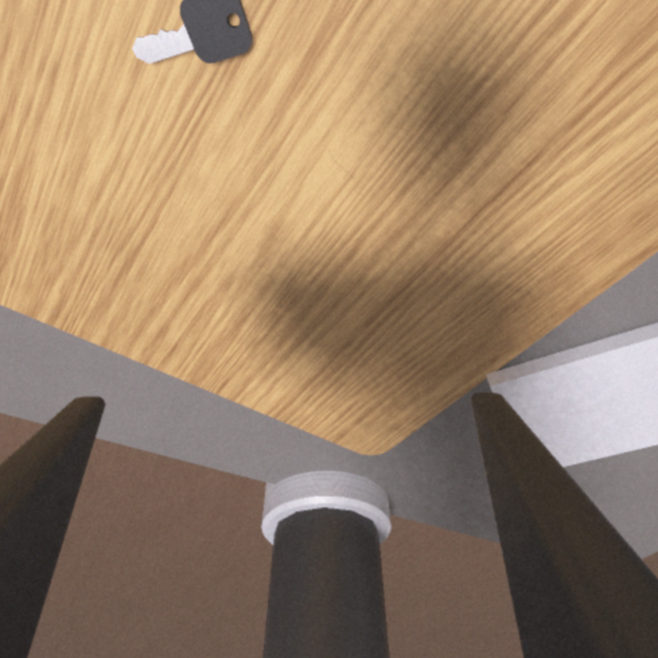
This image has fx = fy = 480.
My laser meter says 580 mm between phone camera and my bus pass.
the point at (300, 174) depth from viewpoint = 181 mm.
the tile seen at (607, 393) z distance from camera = 254 mm.
